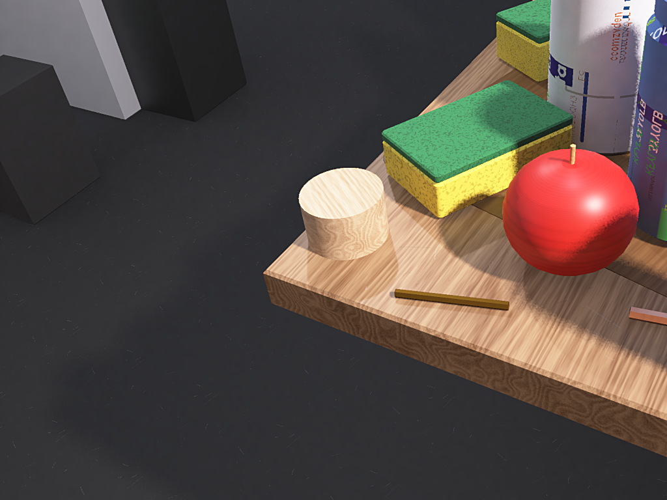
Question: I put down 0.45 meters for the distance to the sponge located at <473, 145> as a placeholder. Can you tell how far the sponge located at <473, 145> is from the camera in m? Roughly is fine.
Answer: 0.44 meters.

